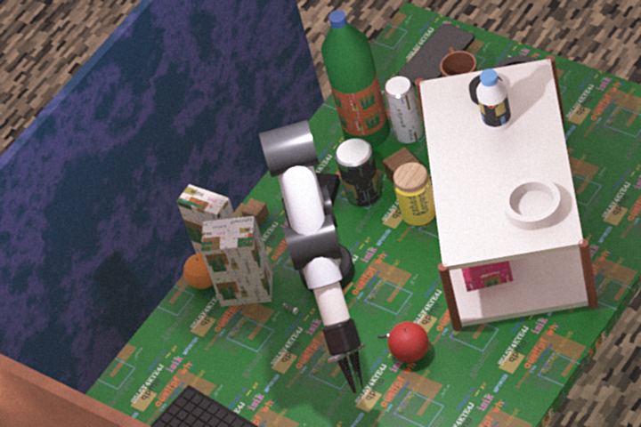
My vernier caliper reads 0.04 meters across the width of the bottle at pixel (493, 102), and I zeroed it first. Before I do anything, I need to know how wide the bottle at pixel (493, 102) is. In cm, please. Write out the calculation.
True size = 4.0 cm (your figure)
No estimate is needed, so the answer is 4.0 cm.
